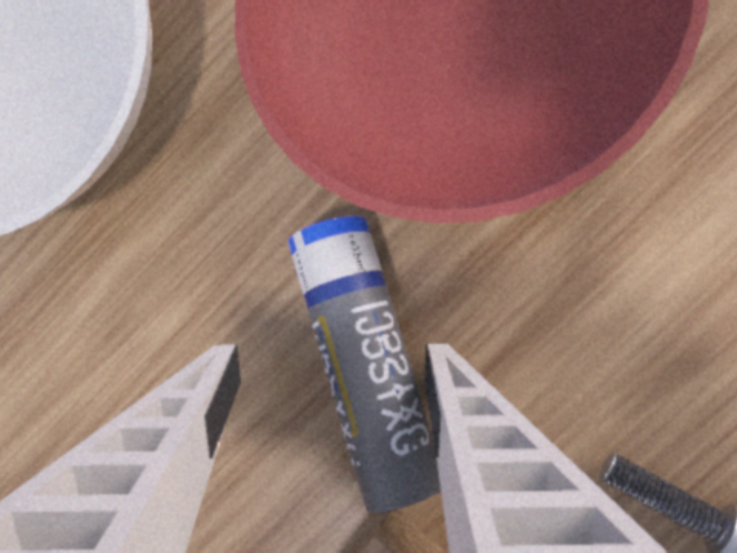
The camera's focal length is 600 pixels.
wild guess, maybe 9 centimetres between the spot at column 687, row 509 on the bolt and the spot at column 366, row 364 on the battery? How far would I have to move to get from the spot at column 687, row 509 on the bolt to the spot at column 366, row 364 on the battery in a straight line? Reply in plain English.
Going straight from the spot at column 687, row 509 on the bolt to the spot at column 366, row 364 on the battery covers 7.9 centimetres.
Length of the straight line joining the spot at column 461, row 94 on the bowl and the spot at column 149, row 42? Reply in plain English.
The segment joining the spot at column 461, row 94 on the bowl and the spot at column 149, row 42 has a length of 8.2 centimetres.
